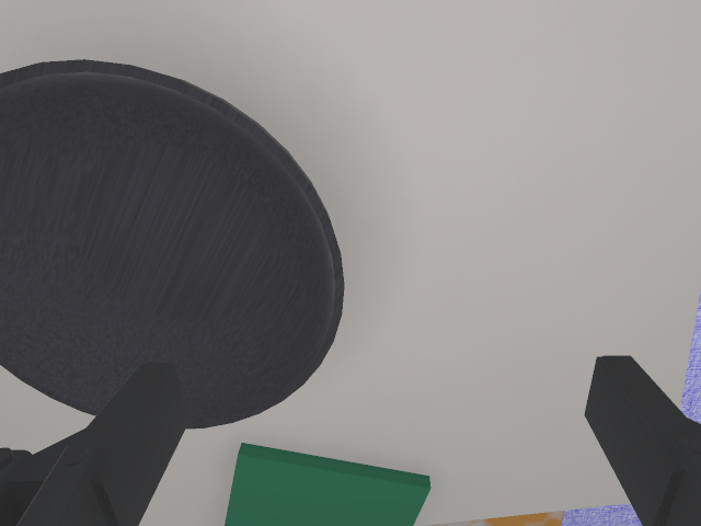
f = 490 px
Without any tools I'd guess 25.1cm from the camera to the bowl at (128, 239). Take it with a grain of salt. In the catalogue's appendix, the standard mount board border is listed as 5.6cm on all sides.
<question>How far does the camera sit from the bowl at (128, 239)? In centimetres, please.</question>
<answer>19cm.</answer>
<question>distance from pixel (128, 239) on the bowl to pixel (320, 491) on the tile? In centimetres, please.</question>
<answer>15.4cm.</answer>
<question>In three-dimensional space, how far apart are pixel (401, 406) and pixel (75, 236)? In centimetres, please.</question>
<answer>15.4cm.</answer>
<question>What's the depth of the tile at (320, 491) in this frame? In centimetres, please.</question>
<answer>24.8cm.</answer>
